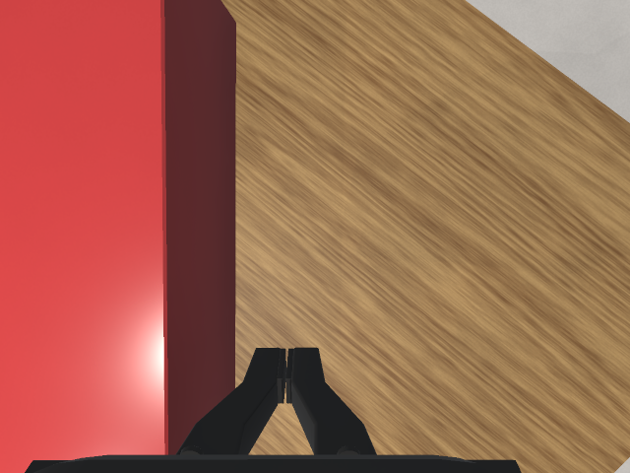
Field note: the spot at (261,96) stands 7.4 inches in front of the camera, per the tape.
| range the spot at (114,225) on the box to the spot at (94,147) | 0.9 inches |
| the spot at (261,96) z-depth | 7.4 inches |
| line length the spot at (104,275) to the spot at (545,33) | 7.5 inches |
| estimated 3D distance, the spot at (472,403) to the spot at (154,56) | 7.2 inches |
